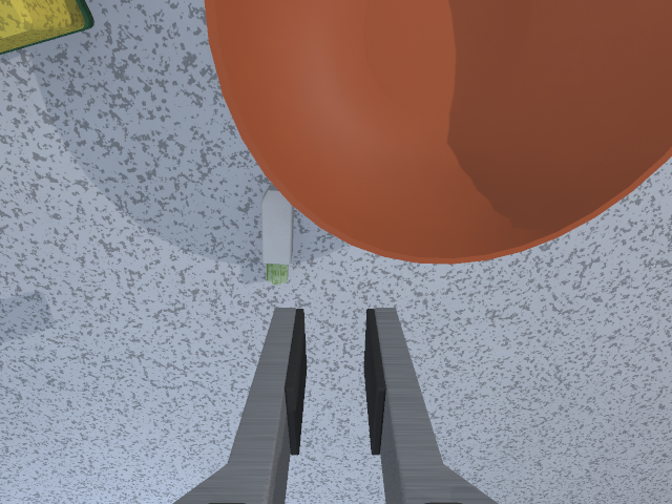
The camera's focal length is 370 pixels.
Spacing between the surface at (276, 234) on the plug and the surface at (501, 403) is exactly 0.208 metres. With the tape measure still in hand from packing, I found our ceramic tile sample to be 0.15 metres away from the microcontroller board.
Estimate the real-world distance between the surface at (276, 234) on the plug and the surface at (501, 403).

According to the information above, 0.208 metres.

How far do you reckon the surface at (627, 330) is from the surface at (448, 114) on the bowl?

0.185 metres

